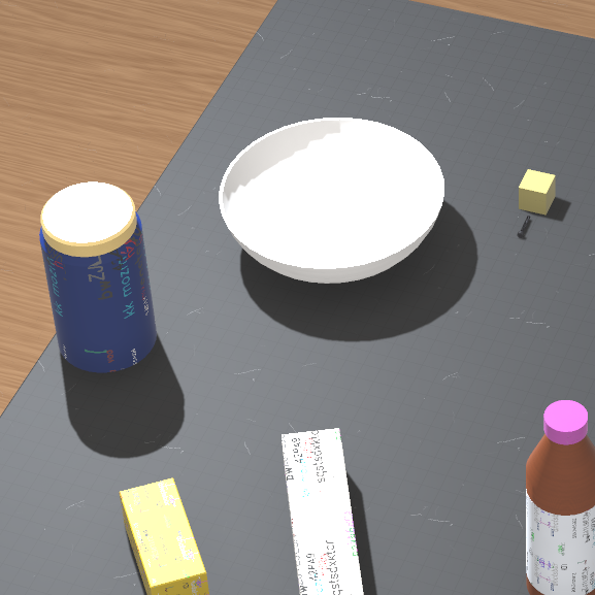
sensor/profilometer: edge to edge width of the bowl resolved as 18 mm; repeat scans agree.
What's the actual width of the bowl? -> Roughly 18cm. The 18 mm figure must have the wrong number or unit.
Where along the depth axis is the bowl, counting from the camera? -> 226cm
